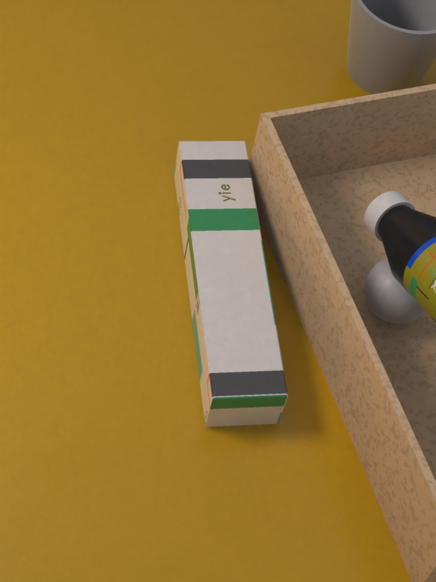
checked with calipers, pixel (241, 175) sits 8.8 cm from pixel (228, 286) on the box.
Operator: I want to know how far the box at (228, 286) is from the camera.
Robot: 78.7 cm
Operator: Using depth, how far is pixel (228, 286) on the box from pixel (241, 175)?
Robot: 8.8 cm
